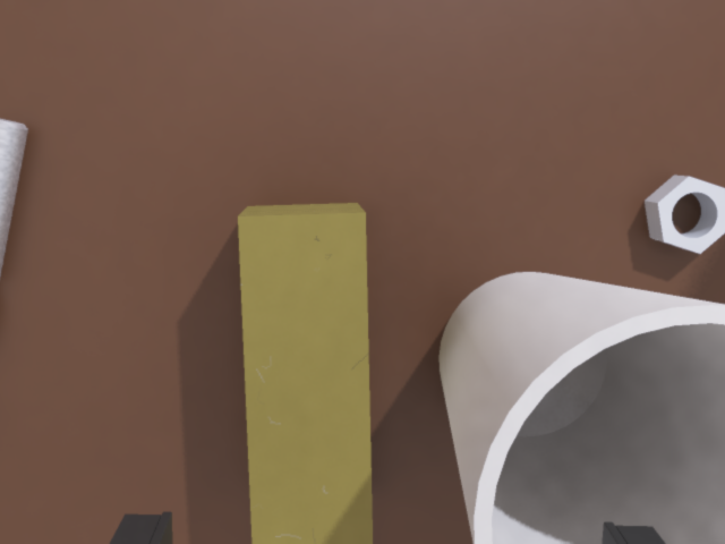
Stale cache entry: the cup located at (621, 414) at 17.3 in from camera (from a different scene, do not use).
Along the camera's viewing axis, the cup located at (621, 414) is 9.6 in out.
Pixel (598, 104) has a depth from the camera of 9.9 in.
